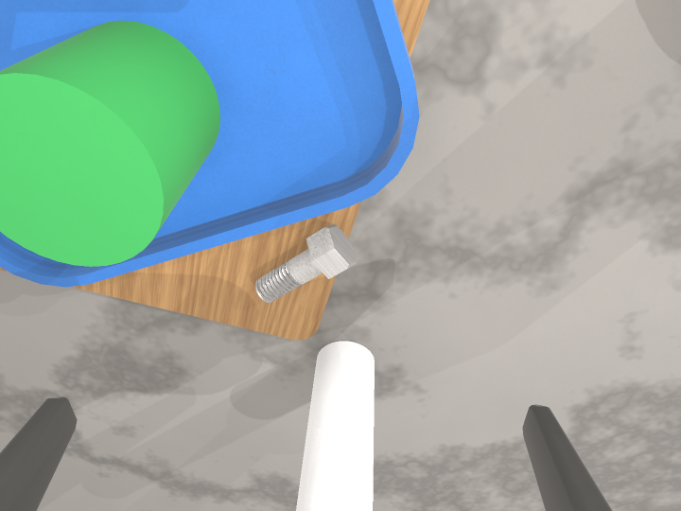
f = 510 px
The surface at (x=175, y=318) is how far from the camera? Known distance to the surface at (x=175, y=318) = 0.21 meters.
0.21 meters.
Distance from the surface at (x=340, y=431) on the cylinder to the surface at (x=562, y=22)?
~0.14 meters.
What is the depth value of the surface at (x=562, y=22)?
~0.14 meters.
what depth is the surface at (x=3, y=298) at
~0.21 meters.
